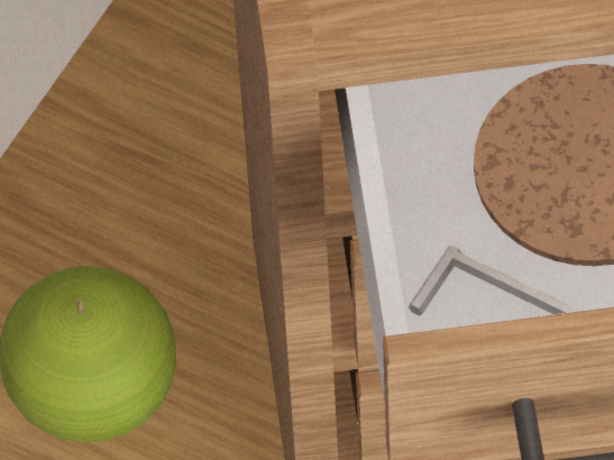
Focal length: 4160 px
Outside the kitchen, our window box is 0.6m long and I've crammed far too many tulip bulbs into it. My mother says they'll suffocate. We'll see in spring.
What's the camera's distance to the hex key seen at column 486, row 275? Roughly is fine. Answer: 1.5m
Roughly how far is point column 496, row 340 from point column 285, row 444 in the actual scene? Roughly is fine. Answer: 0.4m
